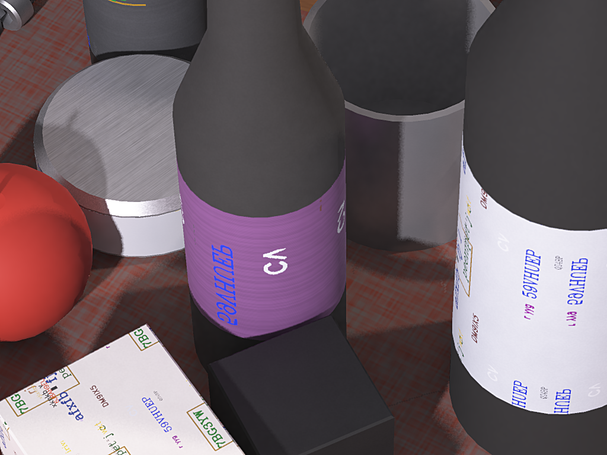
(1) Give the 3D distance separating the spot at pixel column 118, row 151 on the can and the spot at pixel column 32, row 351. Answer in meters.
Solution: roughly 0.09 meters
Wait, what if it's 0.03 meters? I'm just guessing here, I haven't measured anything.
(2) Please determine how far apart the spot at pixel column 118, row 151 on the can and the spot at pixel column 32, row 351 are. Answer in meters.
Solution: roughly 0.09 meters
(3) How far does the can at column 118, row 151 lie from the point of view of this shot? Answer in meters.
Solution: roughly 0.95 meters
